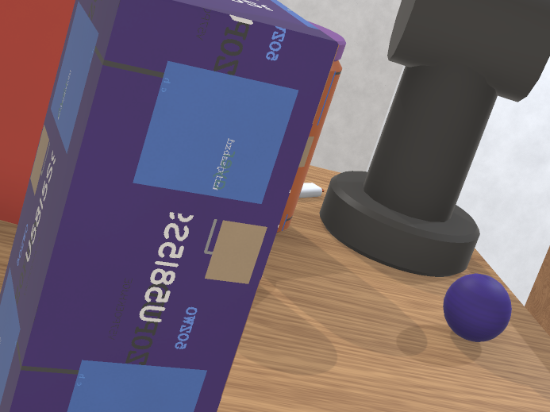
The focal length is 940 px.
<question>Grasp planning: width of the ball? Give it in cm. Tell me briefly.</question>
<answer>Measured across, the ball comes to 4.3 cm.</answer>
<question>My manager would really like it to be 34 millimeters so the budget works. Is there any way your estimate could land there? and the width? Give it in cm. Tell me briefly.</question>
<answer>The width of the ball is 4.3 cm.</answer>
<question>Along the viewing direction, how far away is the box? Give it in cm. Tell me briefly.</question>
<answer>Relative to the camera, the box sits at a depth of 30.8 cm.</answer>
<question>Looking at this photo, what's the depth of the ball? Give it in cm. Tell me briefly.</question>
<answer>The camera is separated from the ball by 59.4 cm.</answer>
